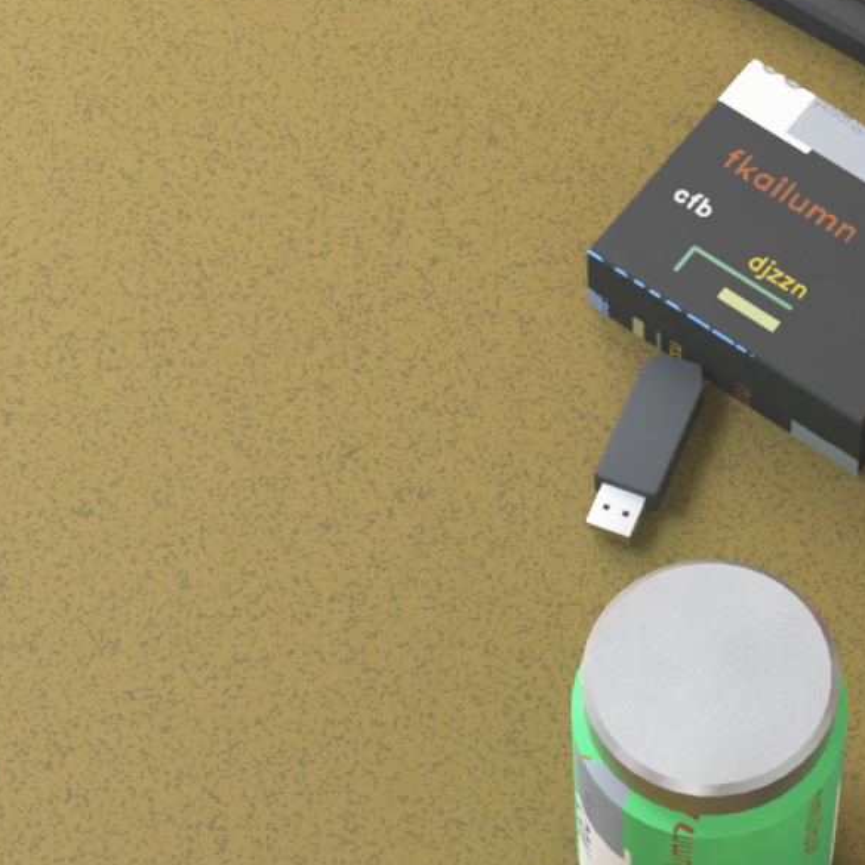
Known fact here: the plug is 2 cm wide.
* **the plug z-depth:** 106 cm
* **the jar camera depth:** 90 cm
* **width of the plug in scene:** 2 cm
